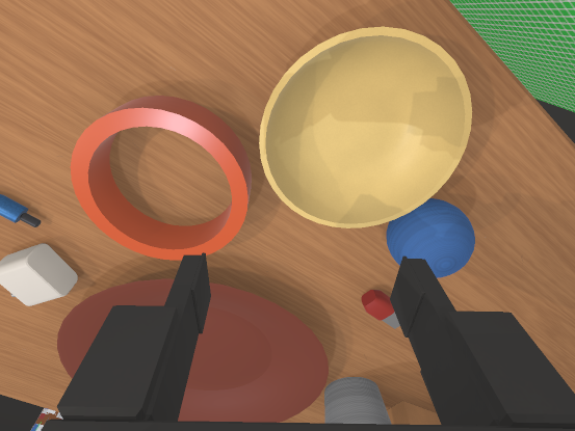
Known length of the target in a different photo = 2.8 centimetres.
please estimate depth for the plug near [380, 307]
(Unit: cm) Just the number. 23.1
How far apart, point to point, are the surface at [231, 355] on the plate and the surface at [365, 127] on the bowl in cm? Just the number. 22.8
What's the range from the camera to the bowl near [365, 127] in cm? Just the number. 16.5
